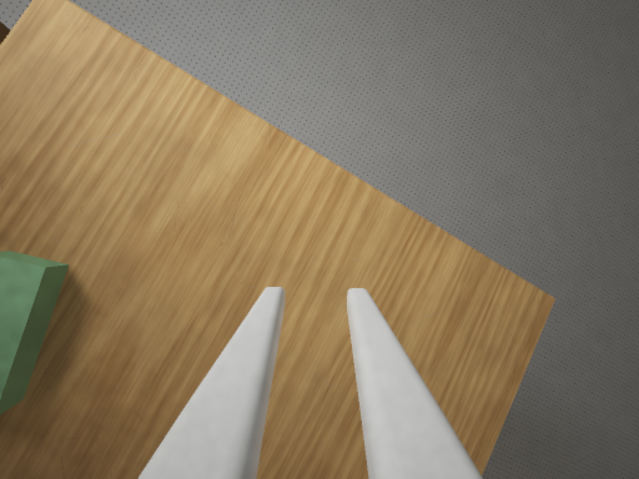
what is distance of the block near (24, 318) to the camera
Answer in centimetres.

19.9

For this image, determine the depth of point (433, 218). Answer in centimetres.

106.1

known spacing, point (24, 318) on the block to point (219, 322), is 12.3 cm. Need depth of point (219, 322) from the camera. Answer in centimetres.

25

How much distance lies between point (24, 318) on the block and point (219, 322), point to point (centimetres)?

12.3

